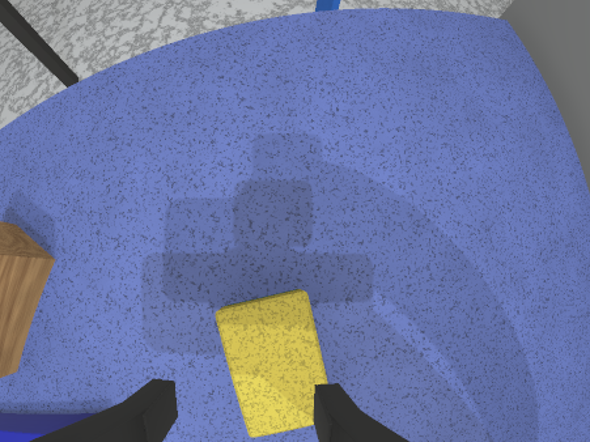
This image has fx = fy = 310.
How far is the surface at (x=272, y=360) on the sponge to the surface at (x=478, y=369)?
6.9 inches
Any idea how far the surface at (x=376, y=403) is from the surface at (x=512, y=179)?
8.9 inches
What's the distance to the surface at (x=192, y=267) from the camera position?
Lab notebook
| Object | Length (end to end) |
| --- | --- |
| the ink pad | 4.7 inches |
7.8 inches
